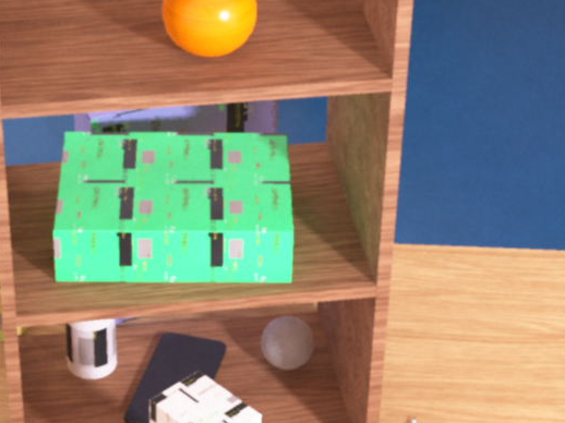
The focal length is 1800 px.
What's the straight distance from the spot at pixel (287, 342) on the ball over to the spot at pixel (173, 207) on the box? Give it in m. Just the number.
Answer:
0.28
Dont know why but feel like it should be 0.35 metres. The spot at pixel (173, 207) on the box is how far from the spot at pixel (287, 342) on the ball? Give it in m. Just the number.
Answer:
0.28
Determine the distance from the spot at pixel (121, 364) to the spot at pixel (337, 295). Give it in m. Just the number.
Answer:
0.34
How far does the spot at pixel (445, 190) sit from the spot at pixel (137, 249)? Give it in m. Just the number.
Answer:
1.91
